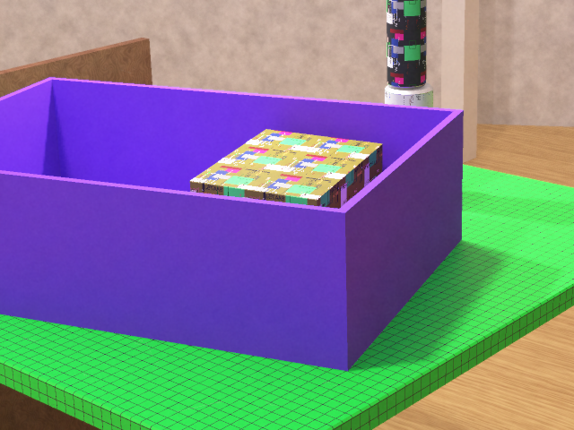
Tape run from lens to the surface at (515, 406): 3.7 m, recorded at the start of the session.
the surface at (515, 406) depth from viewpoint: 3.7 m
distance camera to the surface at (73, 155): 2.4 m
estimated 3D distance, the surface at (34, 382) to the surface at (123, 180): 0.7 m
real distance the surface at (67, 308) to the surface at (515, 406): 2.1 m
